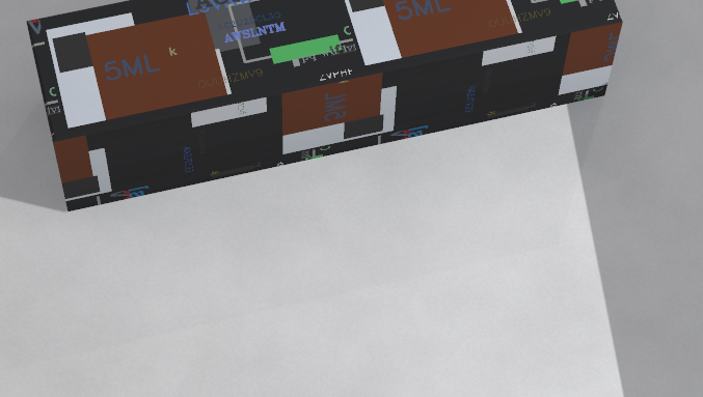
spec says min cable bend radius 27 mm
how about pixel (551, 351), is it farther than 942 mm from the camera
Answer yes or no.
No.
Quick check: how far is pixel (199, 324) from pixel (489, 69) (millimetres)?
117 mm.
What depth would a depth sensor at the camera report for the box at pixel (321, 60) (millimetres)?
594 mm.
